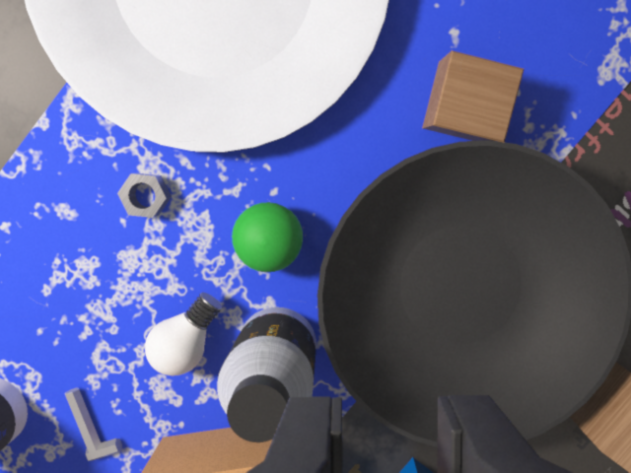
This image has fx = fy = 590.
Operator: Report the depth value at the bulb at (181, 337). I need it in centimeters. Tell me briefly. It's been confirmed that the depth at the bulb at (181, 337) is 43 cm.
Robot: The depth of the bulb at (181, 337) is 43 cm.
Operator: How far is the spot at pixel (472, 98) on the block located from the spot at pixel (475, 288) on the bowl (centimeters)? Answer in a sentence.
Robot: The 3D distance between the spot at pixel (472, 98) on the block and the spot at pixel (475, 288) on the bowl comes to 14.8 cm.
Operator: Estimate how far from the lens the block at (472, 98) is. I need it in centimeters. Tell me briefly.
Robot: The depth of the block at (472, 98) is 38.8 cm.
